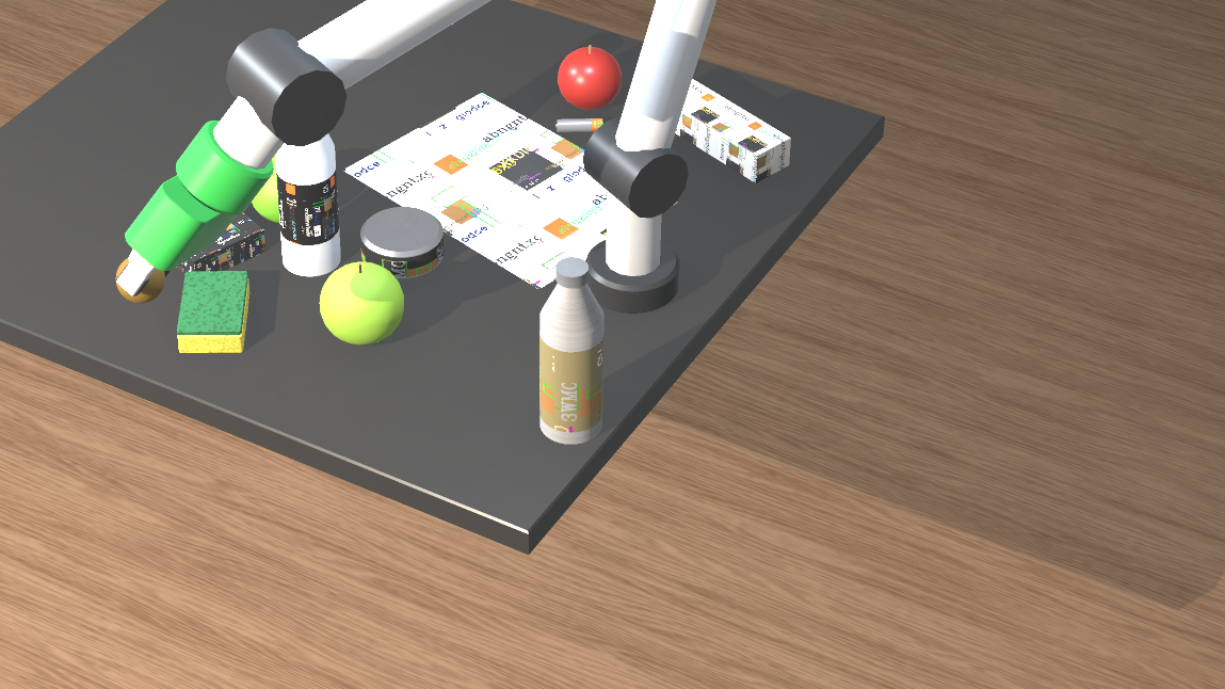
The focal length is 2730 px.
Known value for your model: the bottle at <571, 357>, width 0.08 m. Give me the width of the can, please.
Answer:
0.11 m
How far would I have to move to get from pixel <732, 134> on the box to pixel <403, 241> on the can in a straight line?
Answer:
Straight line: 0.54 m.
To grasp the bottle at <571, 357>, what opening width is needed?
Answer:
0.08 m wide.
